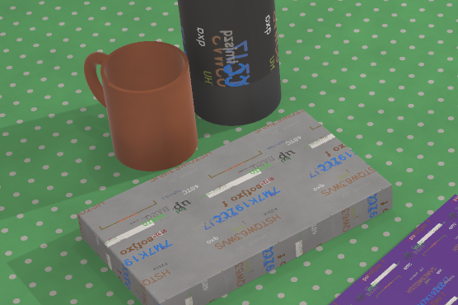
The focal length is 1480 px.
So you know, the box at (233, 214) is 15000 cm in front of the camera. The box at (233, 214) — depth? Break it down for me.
15000 cm can't be right, so I'll go by the picture.
Actual size ≈ 20.6 cm
Opposite edges: (114, 273), (351, 150)
Size in pixels = sqrt((351 - 114)^2 + (273 - 150)^2) = 267 px
Distance from the camera = focal length * actual size / size in pixels = 1480 * 20.6 / 267 = 114.2 cm
